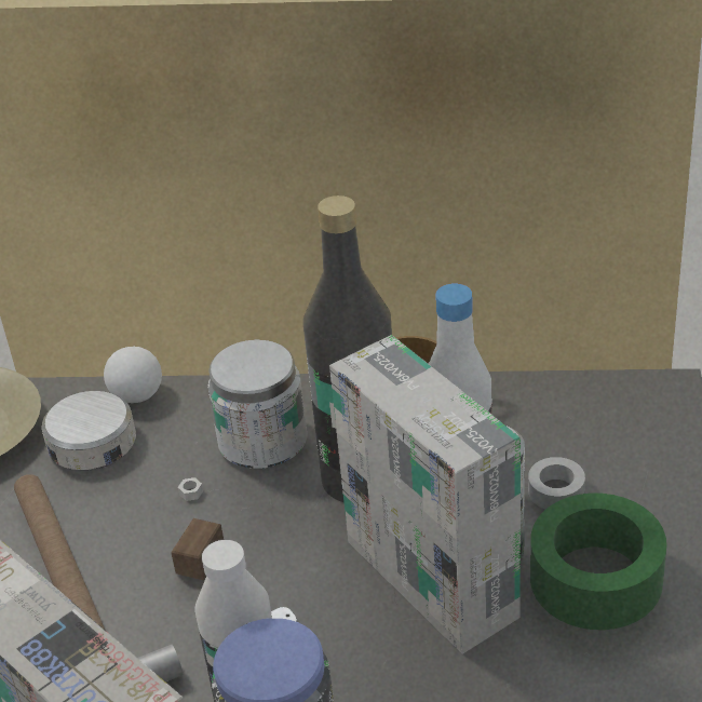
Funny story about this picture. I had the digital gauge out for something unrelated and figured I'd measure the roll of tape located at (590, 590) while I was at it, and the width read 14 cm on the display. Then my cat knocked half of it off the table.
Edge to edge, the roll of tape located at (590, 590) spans 14 cm.
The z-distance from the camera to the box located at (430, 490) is 137.5 cm.
